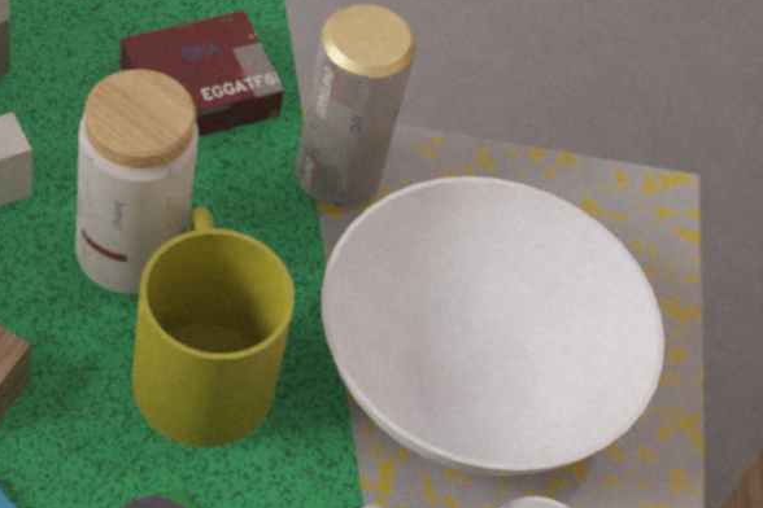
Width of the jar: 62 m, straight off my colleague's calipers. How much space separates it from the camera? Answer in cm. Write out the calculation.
62 m can't be right, so I'll go by the picture.
Real size ≈ 6.2 cm
Edges: (77, 179), (192, 184)
Apparent size = √((192 - 77)² + (184 - 179)²) = 115 px
Focal length ≈ 1760 px
Distance from the camera = focal length · real size / apparent size = 1760 · 6.2 / 115 = 94.9 cm
